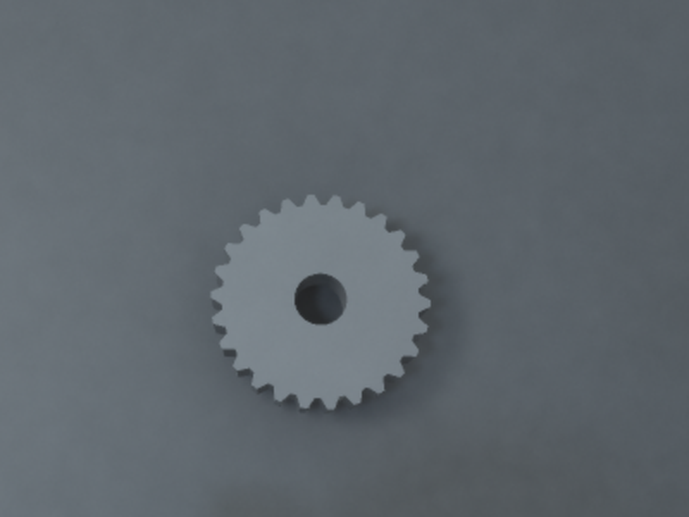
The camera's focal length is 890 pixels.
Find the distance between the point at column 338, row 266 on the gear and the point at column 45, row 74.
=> 8.8 cm
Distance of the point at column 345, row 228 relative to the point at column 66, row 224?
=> 6.6 cm
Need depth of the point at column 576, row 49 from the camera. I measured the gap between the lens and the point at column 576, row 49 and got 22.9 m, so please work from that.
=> About 22.9 cm, going by the photo. Is 22.9 m a typo?
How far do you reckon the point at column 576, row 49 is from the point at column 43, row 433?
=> 15.9 cm
